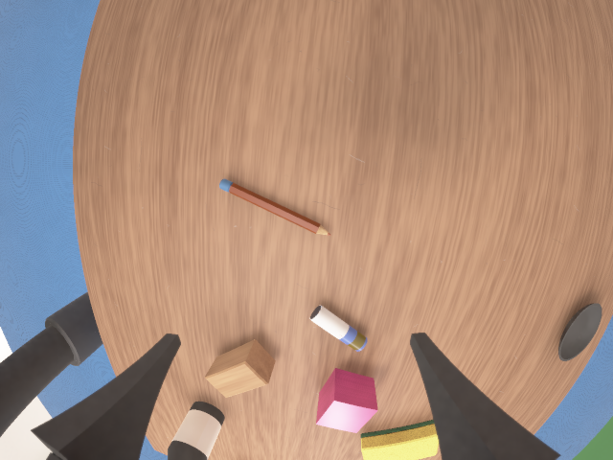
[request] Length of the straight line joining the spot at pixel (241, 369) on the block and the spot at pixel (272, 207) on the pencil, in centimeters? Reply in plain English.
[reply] A straight line from the spot at pixel (241, 369) on the block to the spot at pixel (272, 207) on the pencil would be 13 centimetres long.
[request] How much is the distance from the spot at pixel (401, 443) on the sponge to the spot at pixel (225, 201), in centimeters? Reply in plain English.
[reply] The distance from the spot at pixel (401, 443) on the sponge to the spot at pixel (225, 201) is 31 centimetres.
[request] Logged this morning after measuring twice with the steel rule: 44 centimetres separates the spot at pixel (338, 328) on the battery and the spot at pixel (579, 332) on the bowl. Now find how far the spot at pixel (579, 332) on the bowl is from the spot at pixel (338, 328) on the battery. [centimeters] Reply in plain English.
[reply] The Euclidean distance from the spot at pixel (338, 328) on the battery to the spot at pixel (579, 332) on the bowl measures 44 centimetres.
